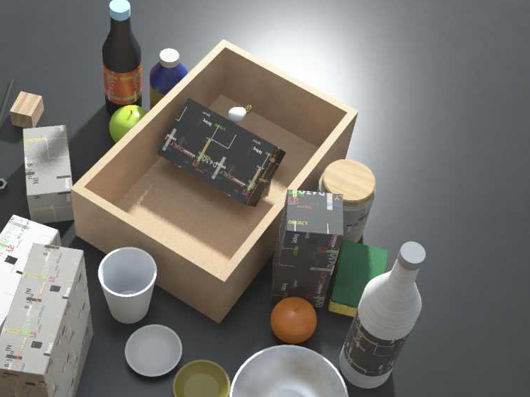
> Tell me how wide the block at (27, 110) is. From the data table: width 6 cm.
6 cm
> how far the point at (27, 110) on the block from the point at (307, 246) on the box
72.1 cm
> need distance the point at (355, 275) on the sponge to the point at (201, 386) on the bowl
Straight line: 36.5 cm.
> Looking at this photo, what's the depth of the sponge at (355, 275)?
Depth: 171.4 cm.
